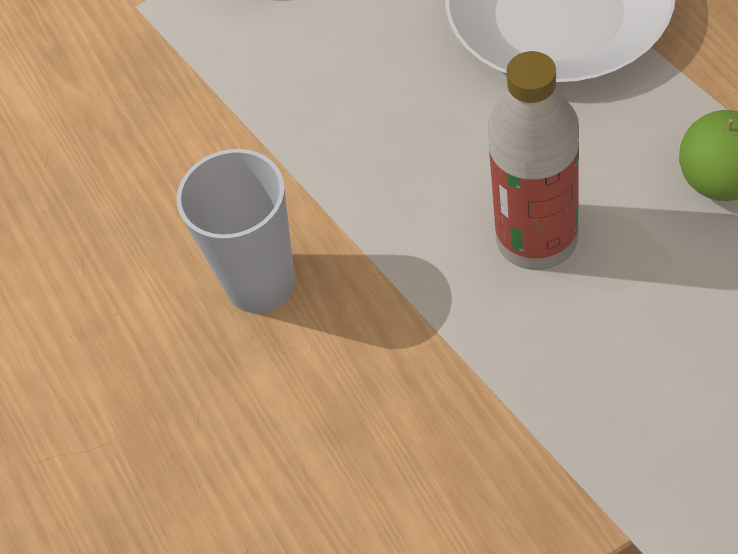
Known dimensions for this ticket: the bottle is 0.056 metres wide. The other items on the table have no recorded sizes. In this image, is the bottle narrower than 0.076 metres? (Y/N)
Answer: Y.
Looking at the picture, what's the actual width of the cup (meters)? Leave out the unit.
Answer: 0.064
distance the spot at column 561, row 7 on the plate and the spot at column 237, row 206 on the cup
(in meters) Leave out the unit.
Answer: 0.318
